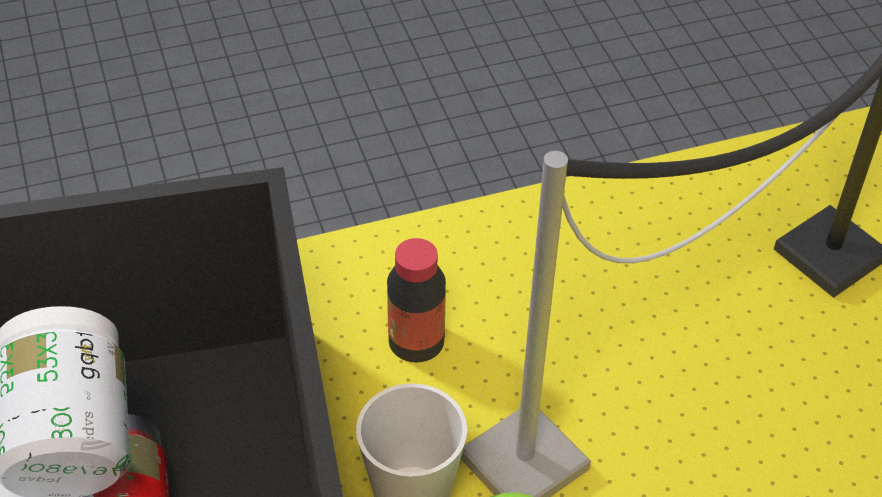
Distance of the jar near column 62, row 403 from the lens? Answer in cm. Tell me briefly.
78.9 centimetres, roughly.
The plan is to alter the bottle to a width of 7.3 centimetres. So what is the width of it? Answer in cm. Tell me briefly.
Probably around 4.1 centimetres.
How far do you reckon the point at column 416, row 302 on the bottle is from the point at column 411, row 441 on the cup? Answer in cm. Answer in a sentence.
That's roughly 9.8 centimetres.
